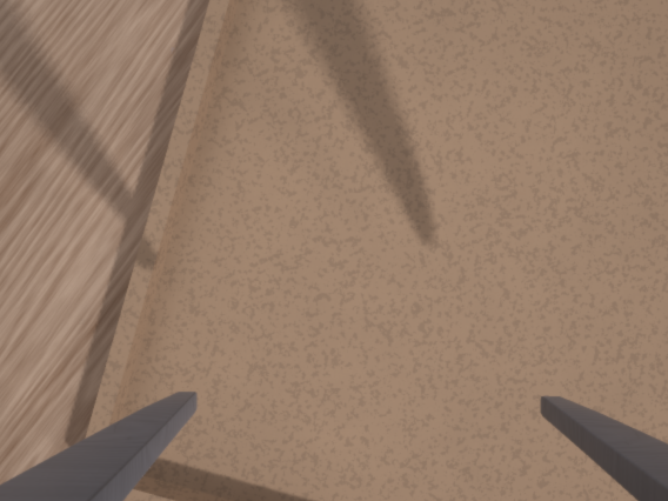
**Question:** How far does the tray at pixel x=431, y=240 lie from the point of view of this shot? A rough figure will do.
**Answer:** Roughly 19 centimetres

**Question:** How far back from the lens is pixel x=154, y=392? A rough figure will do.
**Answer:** Roughly 19 centimetres

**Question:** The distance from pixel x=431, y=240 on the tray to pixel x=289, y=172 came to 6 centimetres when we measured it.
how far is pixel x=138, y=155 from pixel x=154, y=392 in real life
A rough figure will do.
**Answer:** Roughly 9 centimetres

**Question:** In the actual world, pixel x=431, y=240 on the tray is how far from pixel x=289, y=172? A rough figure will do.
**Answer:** 6 centimetres

